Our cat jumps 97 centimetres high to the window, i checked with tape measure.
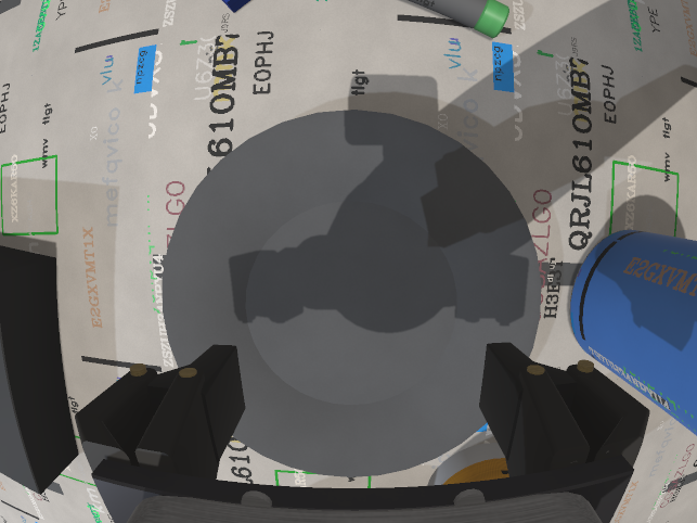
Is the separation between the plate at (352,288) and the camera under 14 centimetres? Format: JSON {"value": false}
